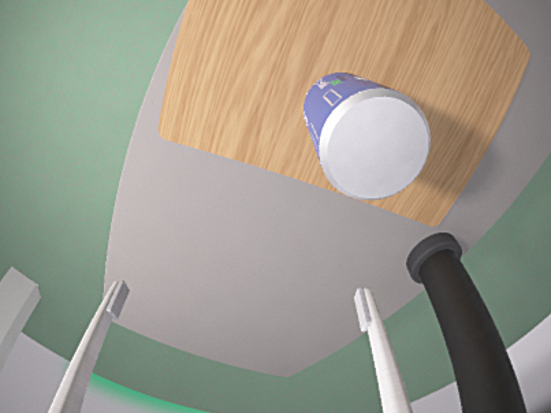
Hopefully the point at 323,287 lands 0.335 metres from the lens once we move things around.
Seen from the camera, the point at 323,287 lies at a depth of 0.385 metres.
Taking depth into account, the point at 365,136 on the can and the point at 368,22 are 0.14 metres apart.
